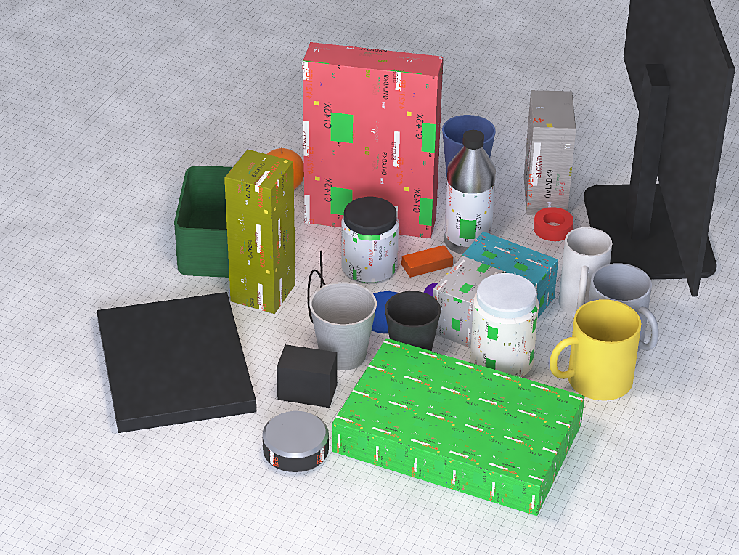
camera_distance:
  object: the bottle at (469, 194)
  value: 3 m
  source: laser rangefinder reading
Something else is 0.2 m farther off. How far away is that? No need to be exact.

3.2 m.

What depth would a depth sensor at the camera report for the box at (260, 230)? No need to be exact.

Approx. 2.9 m.

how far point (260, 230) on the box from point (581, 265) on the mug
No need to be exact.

Approx. 0.5 m.

